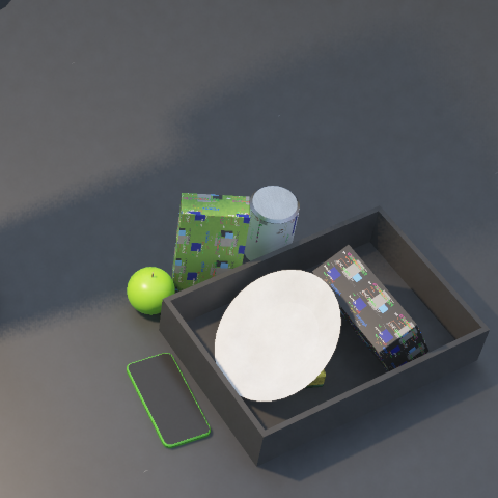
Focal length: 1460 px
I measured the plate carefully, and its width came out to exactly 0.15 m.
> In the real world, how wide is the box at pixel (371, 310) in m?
0.05 m
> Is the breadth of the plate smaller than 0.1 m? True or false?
False.
